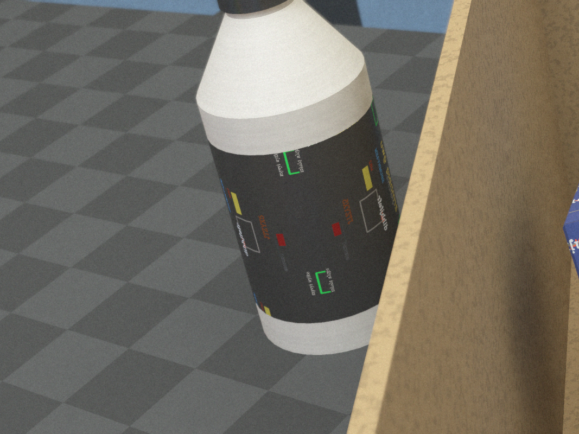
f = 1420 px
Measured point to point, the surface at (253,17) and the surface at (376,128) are 2.5 in apart.
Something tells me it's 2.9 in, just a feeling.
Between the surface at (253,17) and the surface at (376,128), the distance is 2.5 in.
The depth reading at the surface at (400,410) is 9.6 in.
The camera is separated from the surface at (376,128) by 20.8 in.
